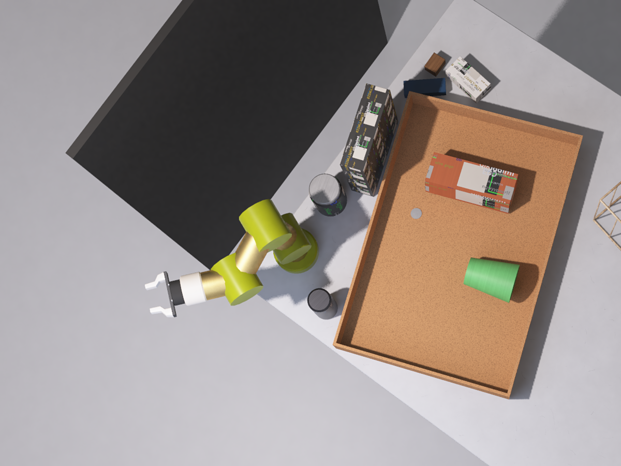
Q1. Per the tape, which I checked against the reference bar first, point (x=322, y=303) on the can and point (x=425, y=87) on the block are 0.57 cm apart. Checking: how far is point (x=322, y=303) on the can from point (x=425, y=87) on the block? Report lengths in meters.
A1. That 0.57 cm doesn't fit this picture. I'd estimate 0.57 m.

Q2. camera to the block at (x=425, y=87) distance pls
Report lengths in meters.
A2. 3.18 m

